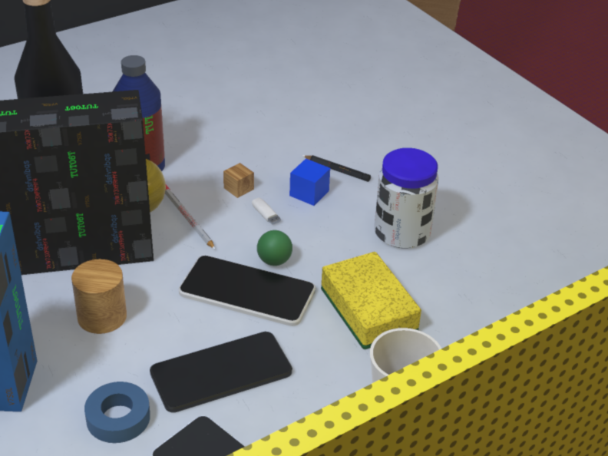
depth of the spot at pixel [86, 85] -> 155.2 cm
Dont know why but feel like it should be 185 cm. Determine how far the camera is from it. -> 155.2 cm
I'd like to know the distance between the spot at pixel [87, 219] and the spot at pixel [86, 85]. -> 41.5 cm
